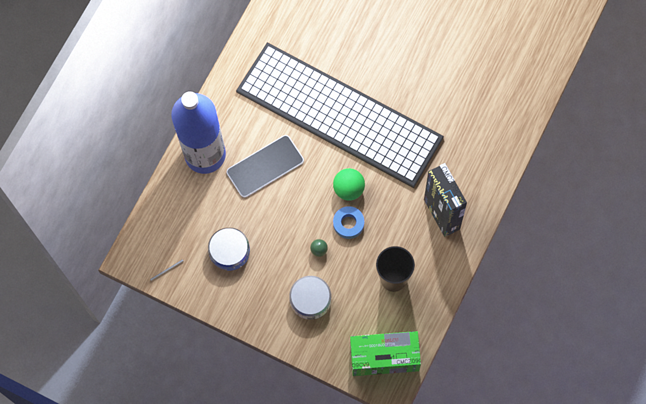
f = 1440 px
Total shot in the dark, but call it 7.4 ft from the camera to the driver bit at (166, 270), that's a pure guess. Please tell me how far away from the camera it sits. 9.7 ft
